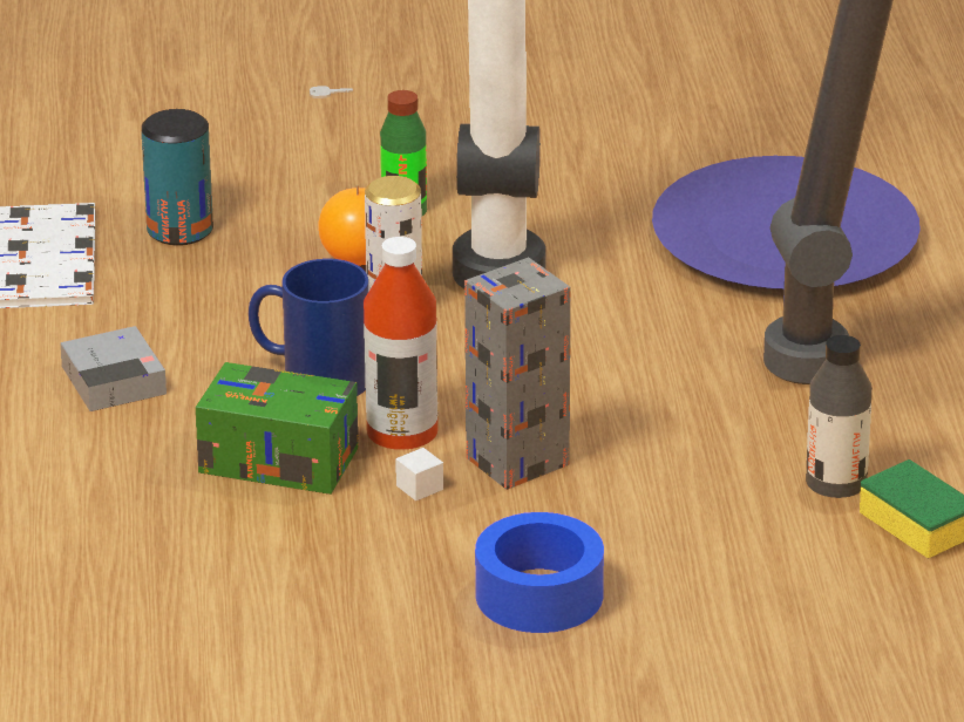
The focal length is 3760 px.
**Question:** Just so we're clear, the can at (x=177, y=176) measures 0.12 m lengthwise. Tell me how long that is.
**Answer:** It's 0.12 m long.

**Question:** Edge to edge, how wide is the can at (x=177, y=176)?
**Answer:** 0.06 m

